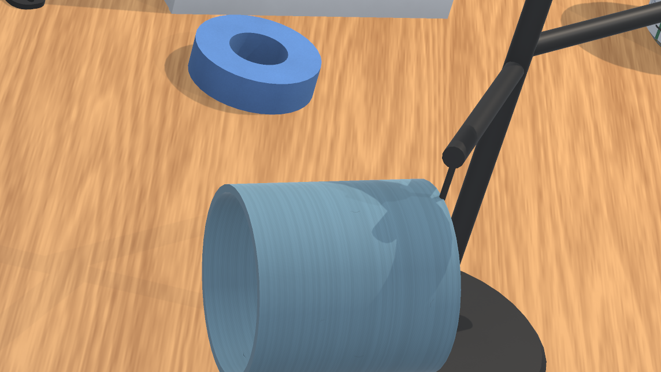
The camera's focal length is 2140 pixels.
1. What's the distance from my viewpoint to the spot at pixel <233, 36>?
1.136 metres
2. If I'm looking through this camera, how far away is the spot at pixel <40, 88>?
1.081 metres
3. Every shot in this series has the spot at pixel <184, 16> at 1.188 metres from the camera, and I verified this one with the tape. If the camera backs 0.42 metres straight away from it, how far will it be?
1.608 metres
